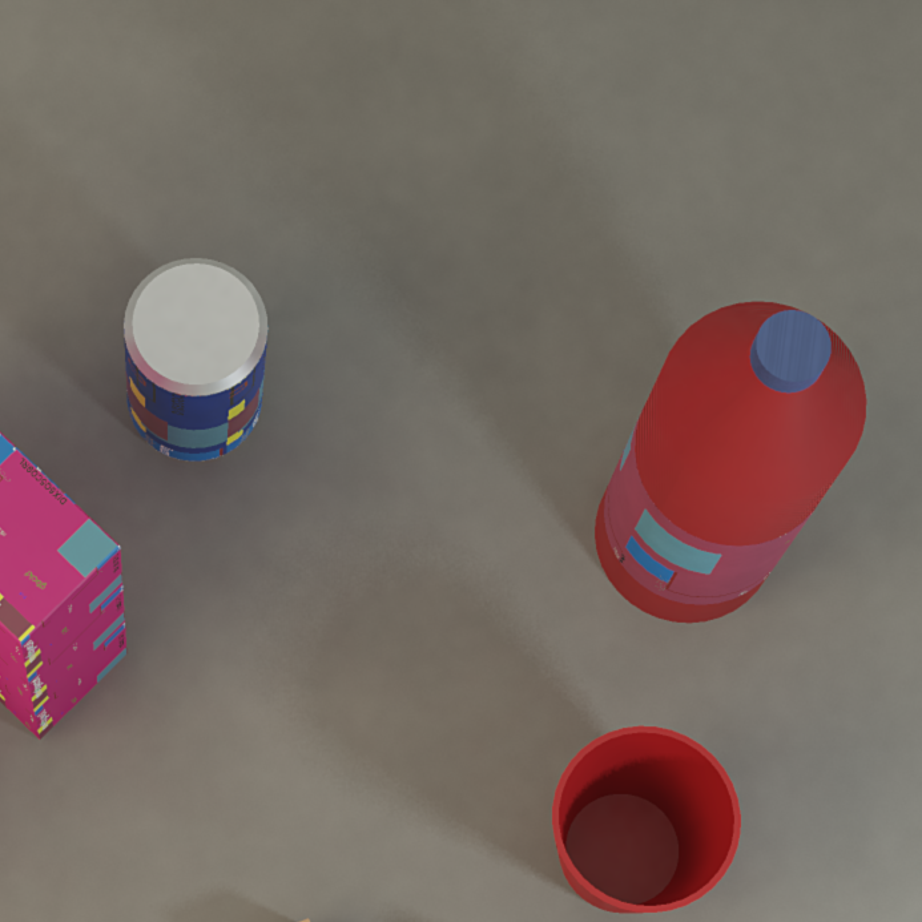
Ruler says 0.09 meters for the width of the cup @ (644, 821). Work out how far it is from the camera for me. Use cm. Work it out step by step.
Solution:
Real size = 9.0 cm, as given
Opposite edges: (552, 819), (740, 819)
Size in pixels = 740 - 552 = 188 px
Focal length ≈ 3540 px
Distance = focal length · real size / size in pixels = 3540 · 9.0 / 188 = 169.5 cm
